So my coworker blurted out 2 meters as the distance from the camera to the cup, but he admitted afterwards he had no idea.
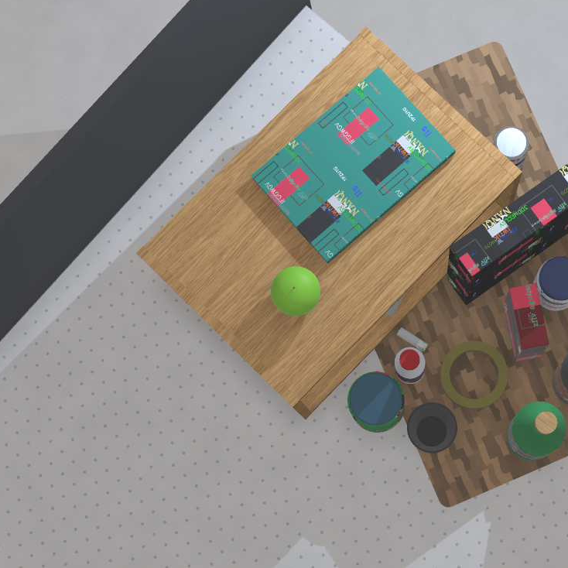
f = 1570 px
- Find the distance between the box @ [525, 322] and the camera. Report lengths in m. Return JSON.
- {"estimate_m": 2.29}
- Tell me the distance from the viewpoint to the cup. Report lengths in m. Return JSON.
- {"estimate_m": 2.43}
